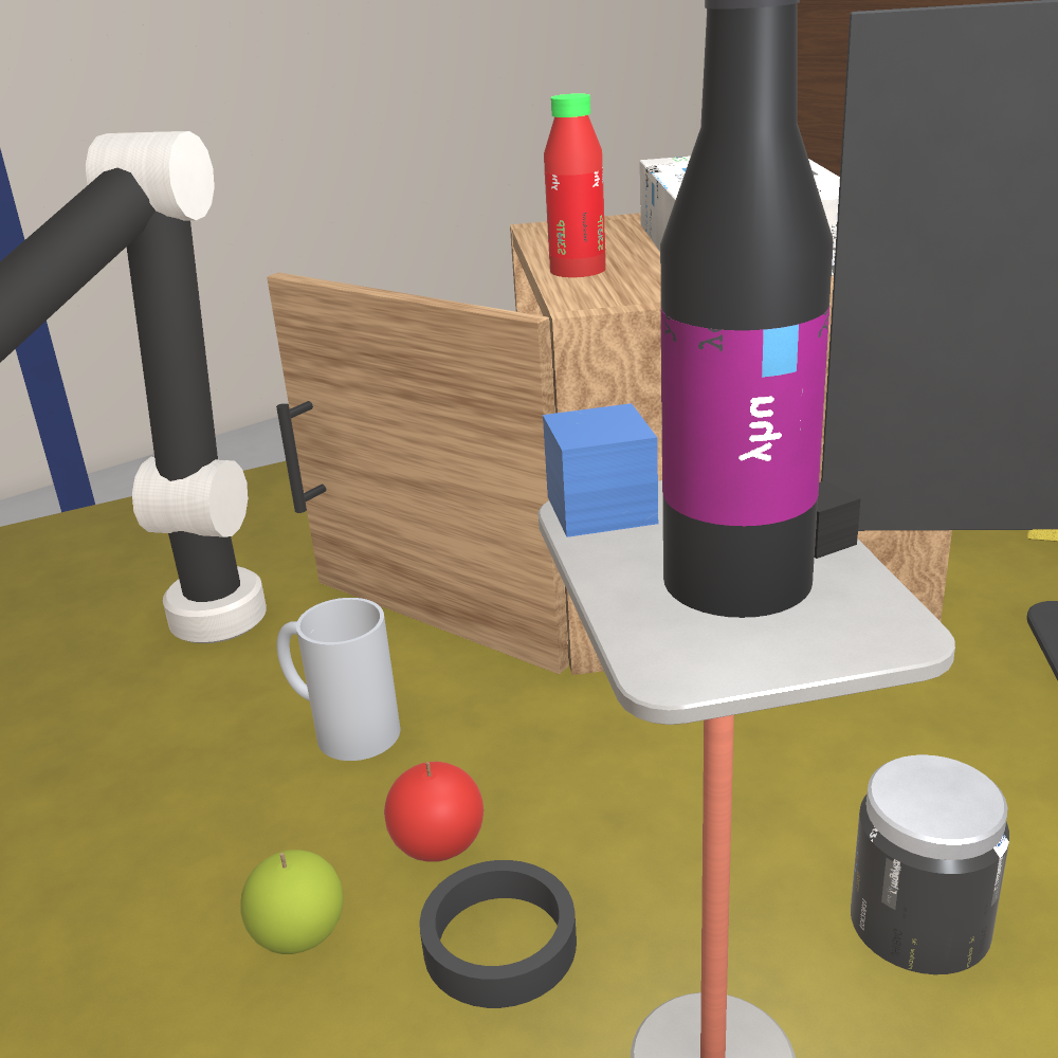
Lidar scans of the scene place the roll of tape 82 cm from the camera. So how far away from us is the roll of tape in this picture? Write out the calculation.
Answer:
Depth ≈ 82.0 cm (as stated)
Answer: 82.0 cm
